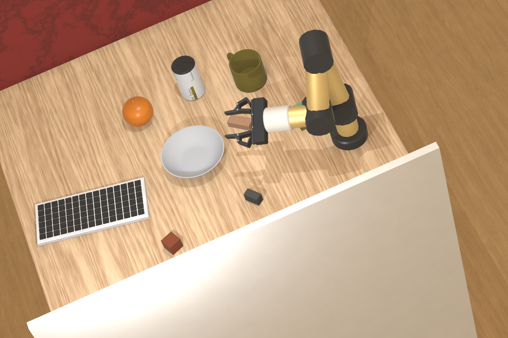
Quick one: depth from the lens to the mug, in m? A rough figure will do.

I'd say 4.1 m.

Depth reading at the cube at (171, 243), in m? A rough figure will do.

Maybe 3.7 m.

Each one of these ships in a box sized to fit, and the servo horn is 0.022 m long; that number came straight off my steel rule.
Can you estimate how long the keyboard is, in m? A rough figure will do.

Approximately 0.3 m.

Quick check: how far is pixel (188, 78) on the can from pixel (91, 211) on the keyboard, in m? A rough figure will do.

approx 0.4 m

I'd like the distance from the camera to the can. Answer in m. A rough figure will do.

It's roughly 4 m from the lens.

